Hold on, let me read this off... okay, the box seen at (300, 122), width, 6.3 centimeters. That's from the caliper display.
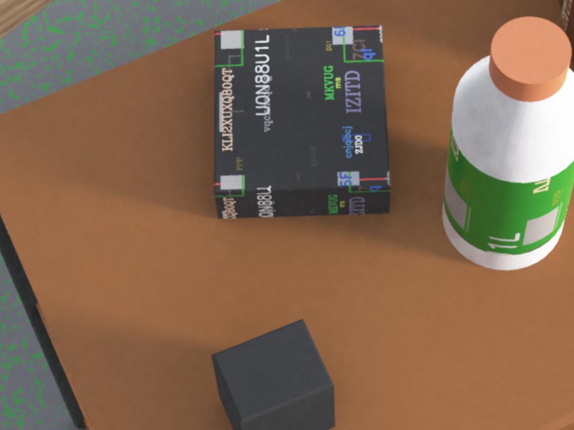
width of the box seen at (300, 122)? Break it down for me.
Actual size = 6.3 cm (from the question)
So the width is 6.3 cm.
